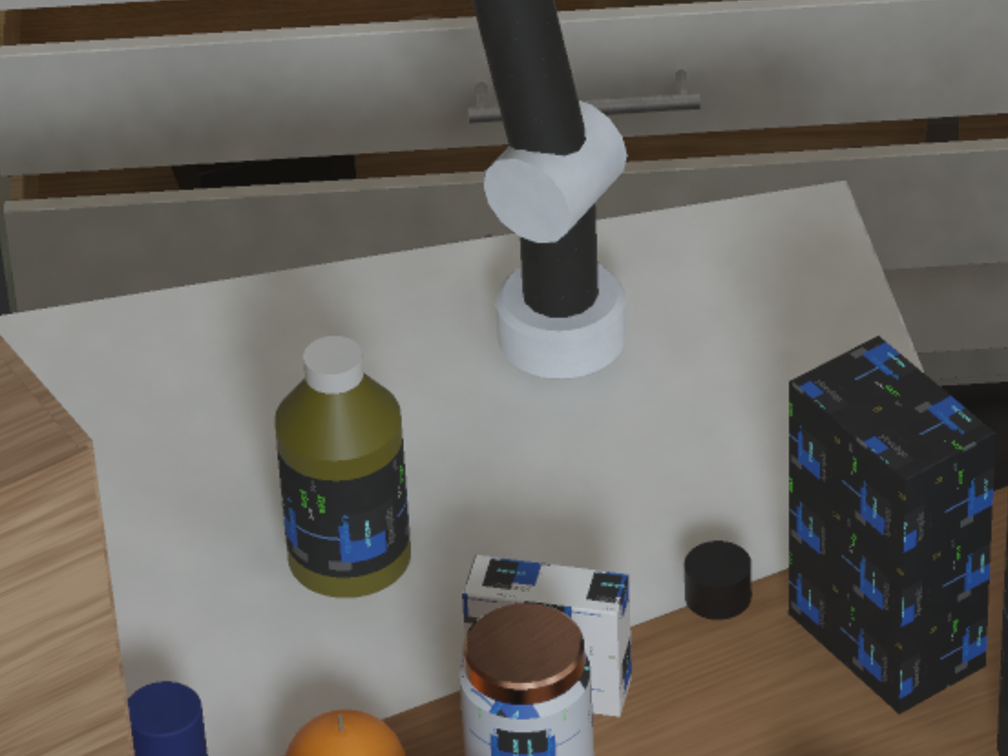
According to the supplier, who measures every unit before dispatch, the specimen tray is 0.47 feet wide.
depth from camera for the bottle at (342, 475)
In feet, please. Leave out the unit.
8
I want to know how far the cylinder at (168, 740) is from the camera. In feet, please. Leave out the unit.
8
